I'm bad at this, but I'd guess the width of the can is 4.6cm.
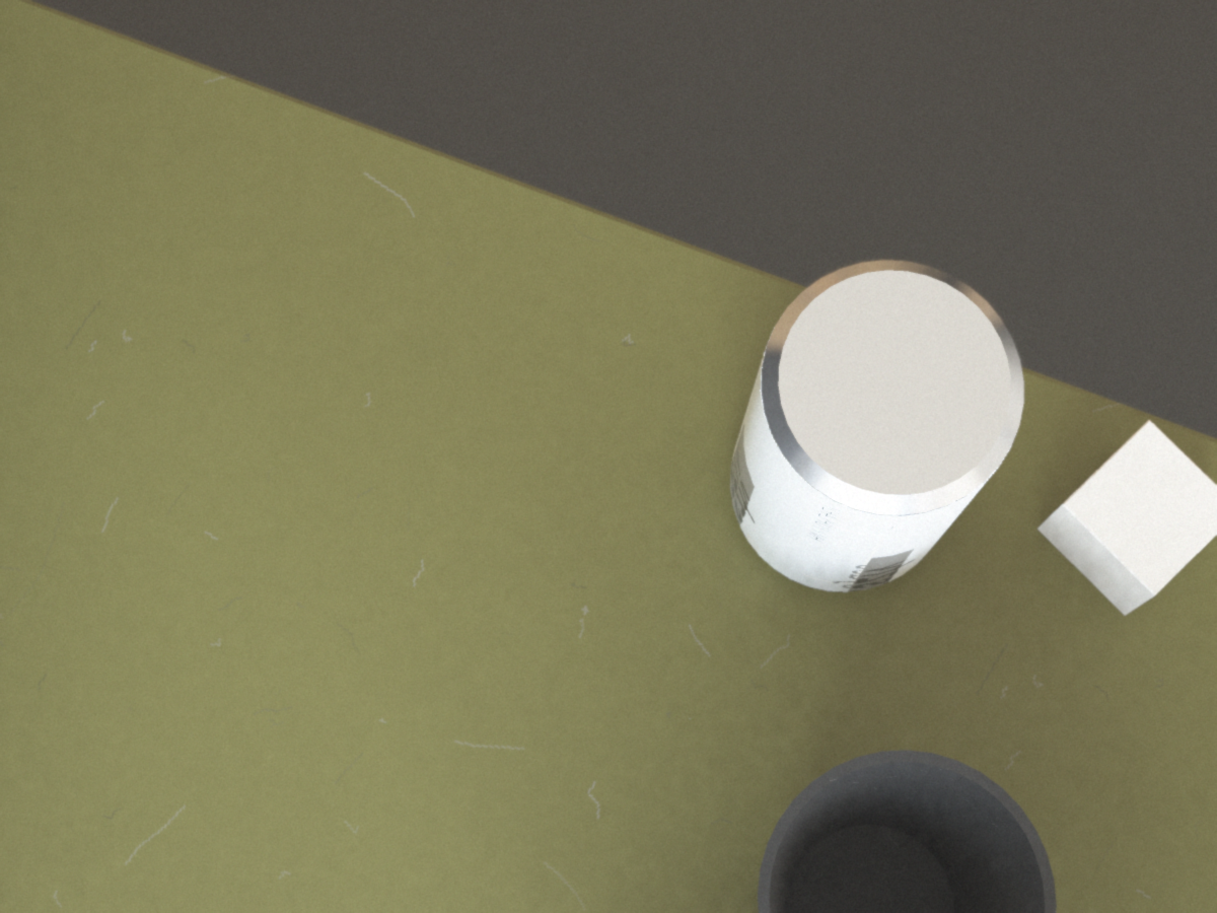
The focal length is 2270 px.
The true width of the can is 6.4cm.
